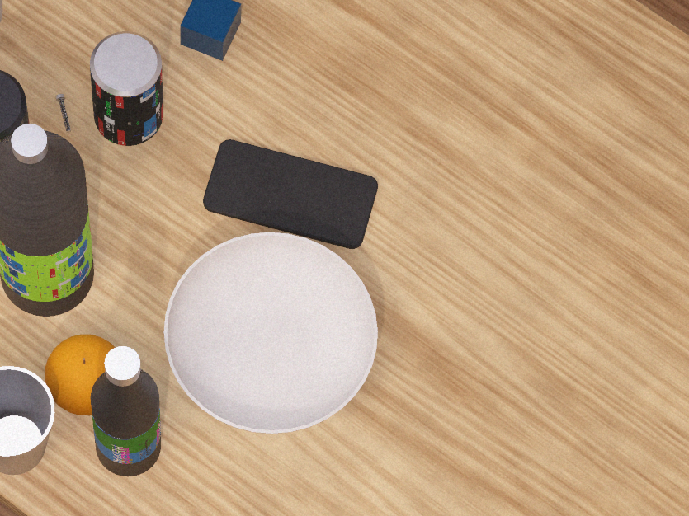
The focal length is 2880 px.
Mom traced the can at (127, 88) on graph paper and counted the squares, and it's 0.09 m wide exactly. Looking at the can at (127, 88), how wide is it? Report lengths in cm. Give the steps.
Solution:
Real size = 9.0 cm (from the question)
There's nothing to calculate: the width is 9.0 cm.
